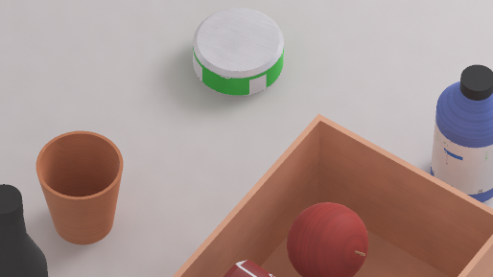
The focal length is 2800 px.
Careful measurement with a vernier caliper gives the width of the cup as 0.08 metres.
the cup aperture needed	0.08 metres.
